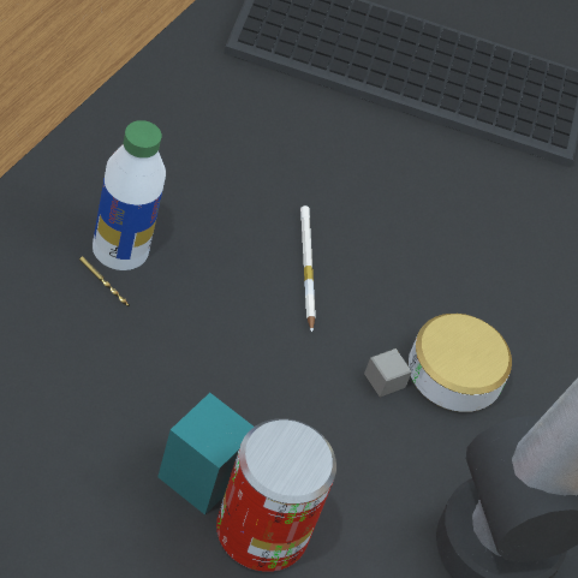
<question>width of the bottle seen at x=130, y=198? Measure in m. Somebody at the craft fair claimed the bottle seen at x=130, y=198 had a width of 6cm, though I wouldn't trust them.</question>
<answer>0.05</answer>
